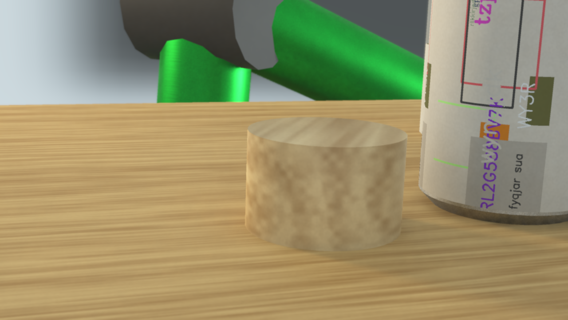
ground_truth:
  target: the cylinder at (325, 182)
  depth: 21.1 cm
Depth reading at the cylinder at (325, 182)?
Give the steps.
Distance from the camera ≈ 21.1 cm (your figure)
Answer: 21.1 cm
